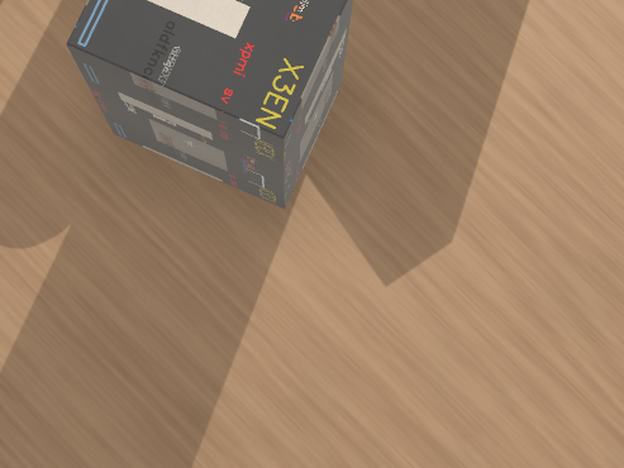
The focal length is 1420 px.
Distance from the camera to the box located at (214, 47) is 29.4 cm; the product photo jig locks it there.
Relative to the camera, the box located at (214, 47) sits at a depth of 29.4 cm.
